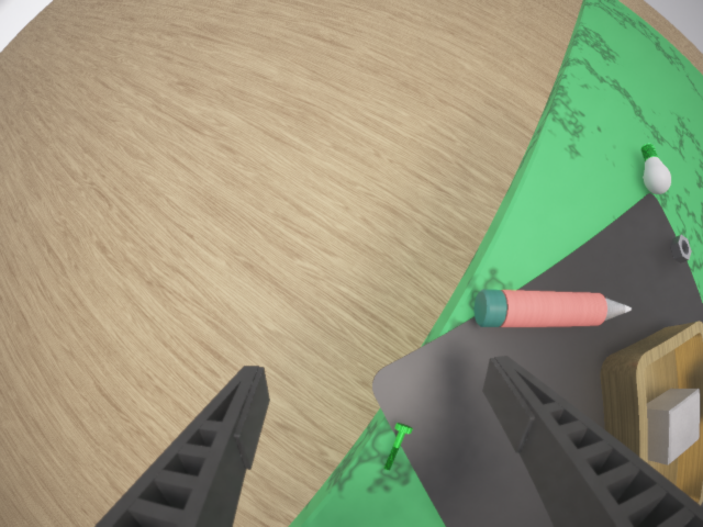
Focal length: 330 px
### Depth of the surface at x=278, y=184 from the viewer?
The z-distance from the camera to the surface at x=278, y=184 is 97.3 centimeters.

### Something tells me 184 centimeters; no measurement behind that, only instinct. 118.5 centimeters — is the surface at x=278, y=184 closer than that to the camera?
Yes

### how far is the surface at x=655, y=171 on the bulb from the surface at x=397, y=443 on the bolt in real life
Straight-line distance, the surface at x=397, y=443 on the bolt to the surface at x=655, y=171 on the bulb: 22.6 centimeters.

